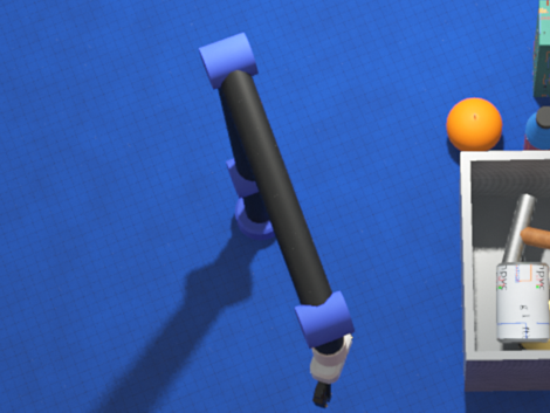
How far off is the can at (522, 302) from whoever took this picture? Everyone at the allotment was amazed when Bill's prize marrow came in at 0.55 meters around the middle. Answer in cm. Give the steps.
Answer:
Real size ≈ 11.1 cm
Opposite edges: (523, 262), (523, 343)
Apparent size = 343 - 262 = 81 px
Focal length ≈ 2470 px
Distance = focal length · real size / apparent size = 2470 · 11.1 / 81 = 338.5 cm
